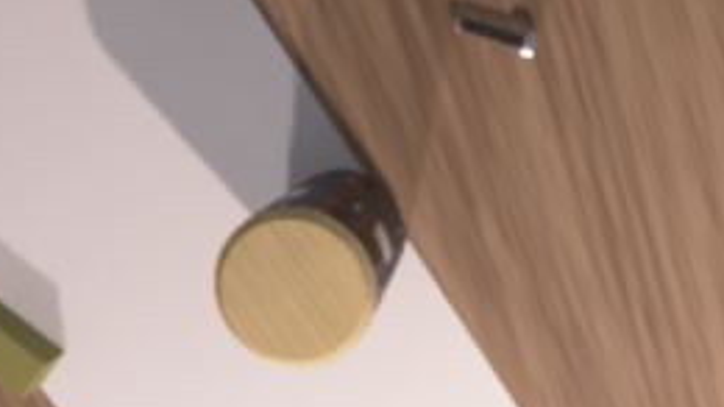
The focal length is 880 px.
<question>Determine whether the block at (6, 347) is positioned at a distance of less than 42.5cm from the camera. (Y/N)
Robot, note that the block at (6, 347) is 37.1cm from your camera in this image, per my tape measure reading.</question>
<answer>Y</answer>
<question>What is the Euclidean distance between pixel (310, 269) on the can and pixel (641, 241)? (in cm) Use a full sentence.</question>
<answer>In the real scene, pixel (310, 269) on the can and pixel (641, 241) are separated by 14.7cm, point to point.</answer>
